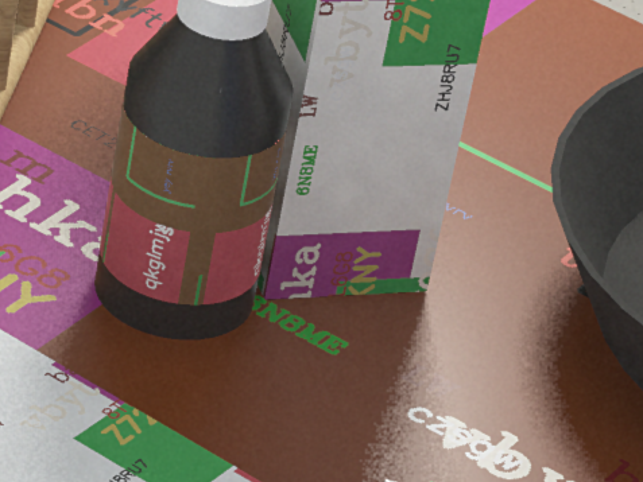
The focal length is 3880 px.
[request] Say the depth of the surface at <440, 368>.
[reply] 1.32 meters.
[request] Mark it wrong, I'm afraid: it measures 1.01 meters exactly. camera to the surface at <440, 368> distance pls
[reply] 1.01 meters.
